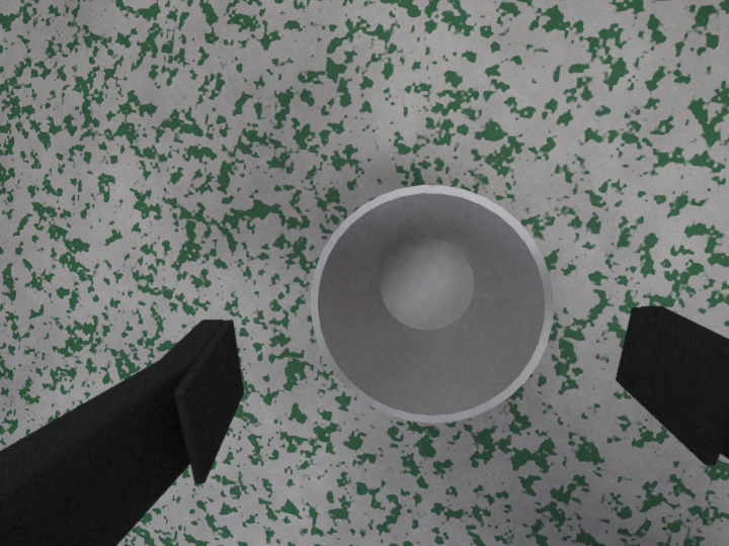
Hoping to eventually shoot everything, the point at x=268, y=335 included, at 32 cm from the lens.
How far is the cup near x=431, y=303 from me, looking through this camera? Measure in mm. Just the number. 241
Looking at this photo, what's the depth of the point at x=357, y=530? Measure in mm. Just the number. 261
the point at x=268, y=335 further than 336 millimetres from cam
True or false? false
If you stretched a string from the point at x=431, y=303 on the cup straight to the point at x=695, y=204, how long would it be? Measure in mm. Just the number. 157
